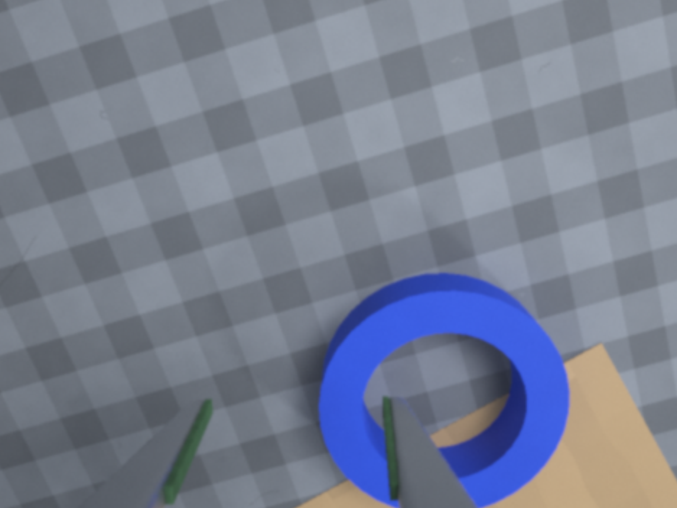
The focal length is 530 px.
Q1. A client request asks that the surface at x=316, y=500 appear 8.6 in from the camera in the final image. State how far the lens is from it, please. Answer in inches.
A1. Approx. 11.4 in.

